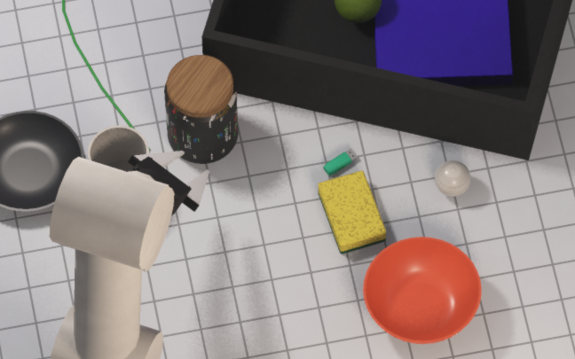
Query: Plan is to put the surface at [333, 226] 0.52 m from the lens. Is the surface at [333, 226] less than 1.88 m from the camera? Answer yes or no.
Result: no
